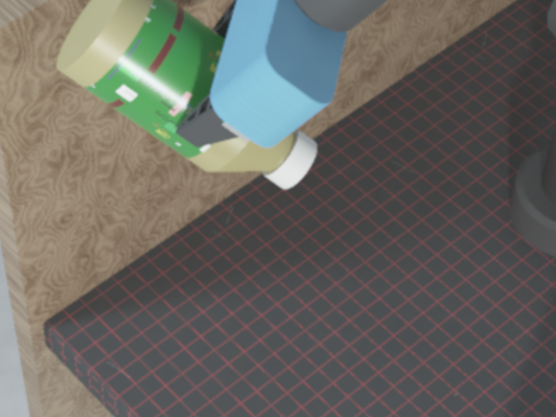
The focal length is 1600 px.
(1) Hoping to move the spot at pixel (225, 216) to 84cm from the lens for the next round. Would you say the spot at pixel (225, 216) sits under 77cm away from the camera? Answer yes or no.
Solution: no
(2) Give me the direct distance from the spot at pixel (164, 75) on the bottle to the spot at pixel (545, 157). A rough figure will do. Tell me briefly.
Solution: Roughly 41cm.
